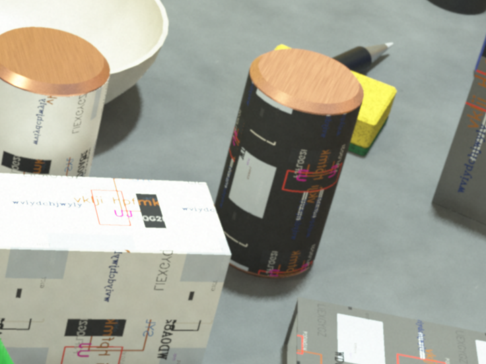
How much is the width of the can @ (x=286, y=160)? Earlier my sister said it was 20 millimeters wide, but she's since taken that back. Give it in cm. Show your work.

Distance from the camera ≈ 87.0 cm
Edge pixels: (229, 147), (338, 180)
Apparent size = √((338 - 229)² + (180 - 147)²) = 114 px
Focal length ≈ 1540 px
Actual size = distance from the camera × apparent size / focal length = 87.0 × 114 / 1540 = 6.4 cm
